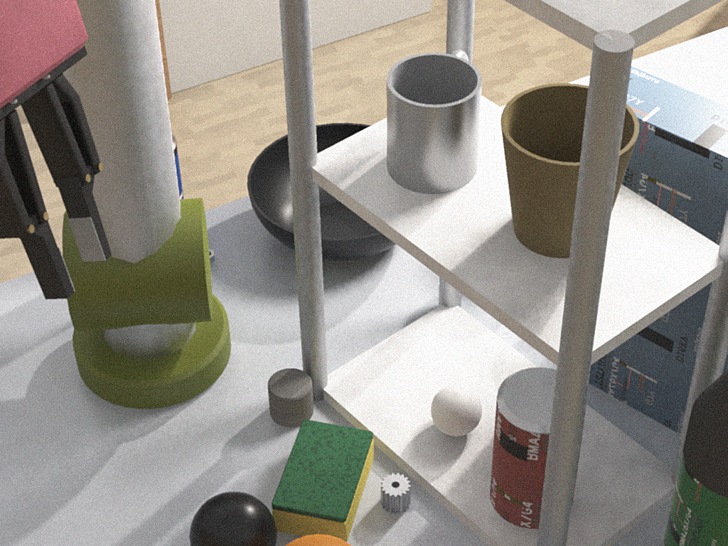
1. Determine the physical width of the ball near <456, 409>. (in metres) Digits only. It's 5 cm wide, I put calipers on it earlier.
0.05
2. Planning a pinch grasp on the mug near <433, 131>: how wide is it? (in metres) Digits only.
0.079
